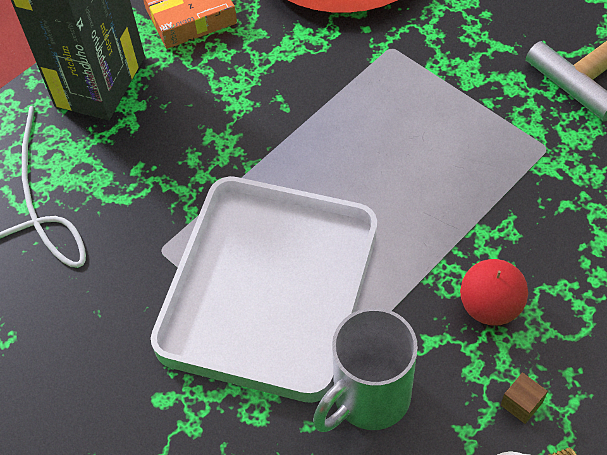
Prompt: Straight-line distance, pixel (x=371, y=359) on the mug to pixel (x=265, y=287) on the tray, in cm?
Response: 12.5 centimeters

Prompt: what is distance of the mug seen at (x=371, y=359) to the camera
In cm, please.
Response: 90.2 centimeters

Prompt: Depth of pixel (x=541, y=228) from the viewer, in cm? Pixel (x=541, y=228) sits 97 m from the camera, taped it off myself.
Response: It looks closer to 97.3 centimeters, so I'd double-check that 97 m.

